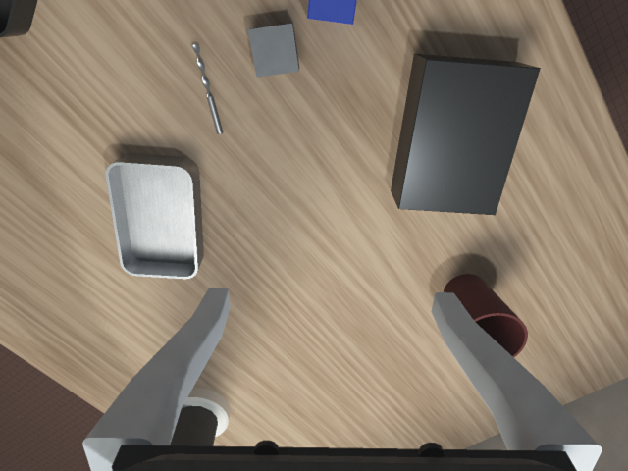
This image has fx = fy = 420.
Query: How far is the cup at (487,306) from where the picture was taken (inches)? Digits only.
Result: 17.2
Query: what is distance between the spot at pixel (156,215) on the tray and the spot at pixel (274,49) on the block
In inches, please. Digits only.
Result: 8.7
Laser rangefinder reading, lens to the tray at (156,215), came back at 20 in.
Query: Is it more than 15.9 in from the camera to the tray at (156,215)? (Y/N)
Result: Y
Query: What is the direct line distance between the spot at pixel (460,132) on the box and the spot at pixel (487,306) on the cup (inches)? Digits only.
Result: 7.9
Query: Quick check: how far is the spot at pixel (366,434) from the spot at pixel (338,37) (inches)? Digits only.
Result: 23.9
